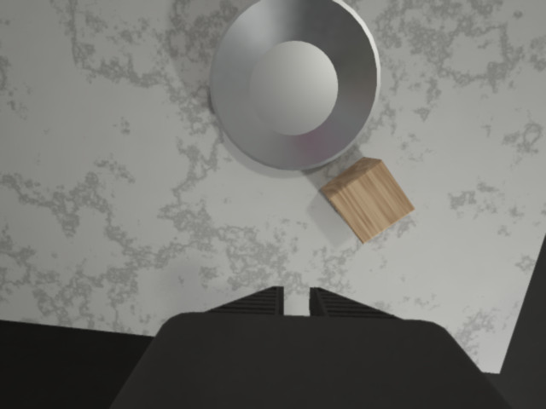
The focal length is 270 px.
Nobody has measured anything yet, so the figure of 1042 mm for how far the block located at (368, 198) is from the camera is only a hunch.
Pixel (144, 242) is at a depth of 298 mm.
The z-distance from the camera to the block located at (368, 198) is 224 mm.
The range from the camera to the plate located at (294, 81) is 252 mm.
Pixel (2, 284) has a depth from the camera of 317 mm.
